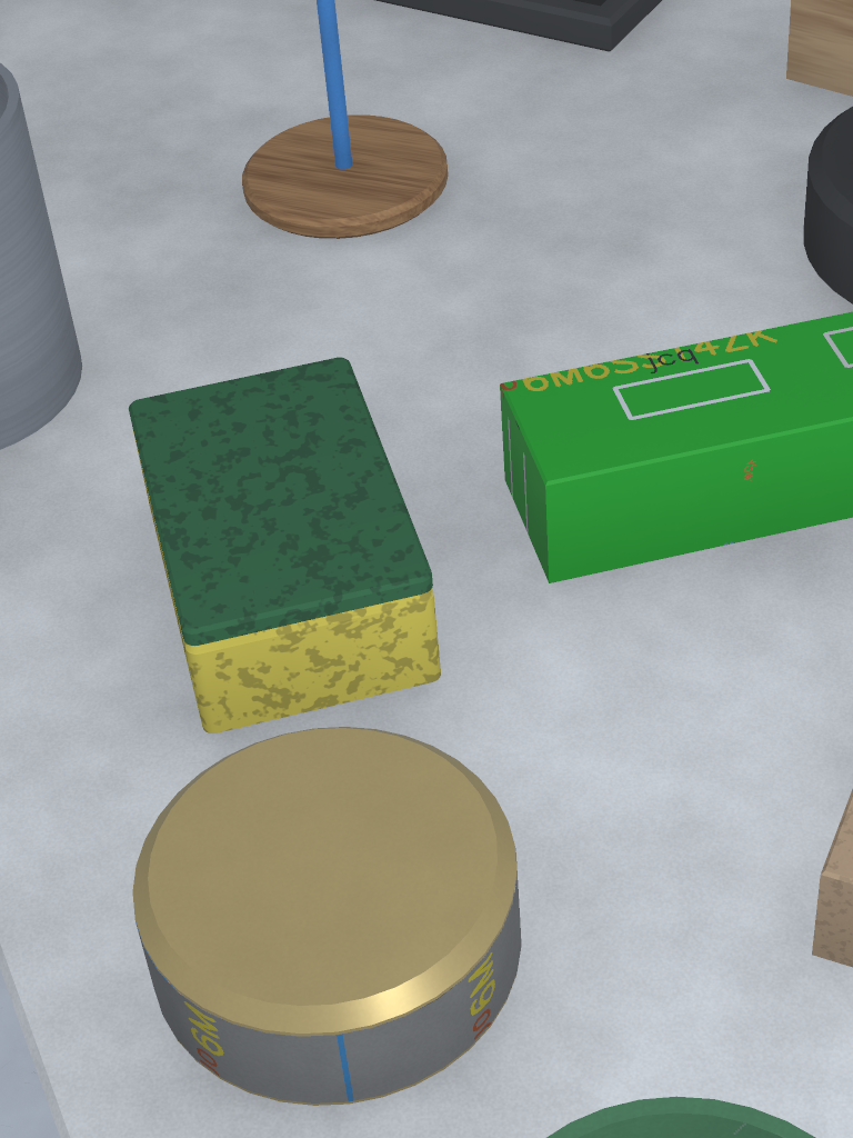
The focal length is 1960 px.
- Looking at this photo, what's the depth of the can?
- 419 mm
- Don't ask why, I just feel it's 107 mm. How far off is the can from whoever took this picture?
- 419 mm
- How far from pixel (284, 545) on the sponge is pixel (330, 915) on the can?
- 116 mm
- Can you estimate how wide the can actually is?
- 83 mm
